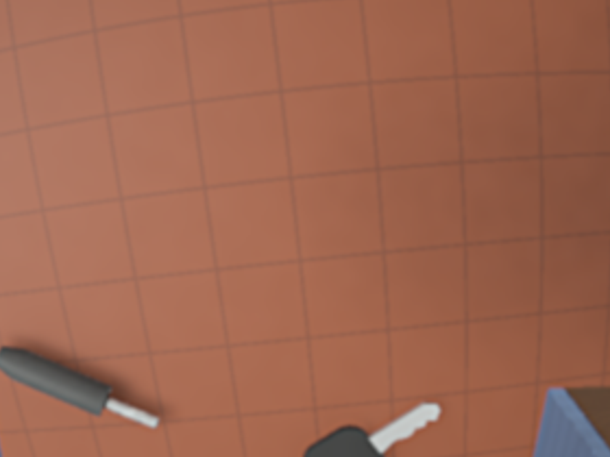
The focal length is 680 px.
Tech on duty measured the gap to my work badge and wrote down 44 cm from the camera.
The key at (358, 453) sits 21 cm from the camera.
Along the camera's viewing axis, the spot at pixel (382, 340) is 21 cm out.
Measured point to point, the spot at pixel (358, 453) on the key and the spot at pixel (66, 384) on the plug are 10 cm apart.
